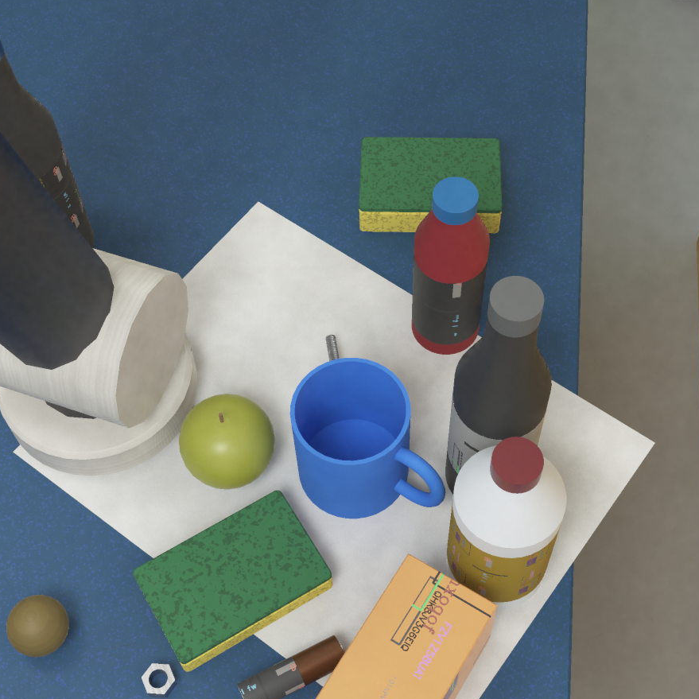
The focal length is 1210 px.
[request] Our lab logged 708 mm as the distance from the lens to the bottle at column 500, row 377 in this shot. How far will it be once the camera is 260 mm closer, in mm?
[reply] 448 mm
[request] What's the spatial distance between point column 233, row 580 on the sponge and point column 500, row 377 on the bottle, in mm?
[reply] 235 mm
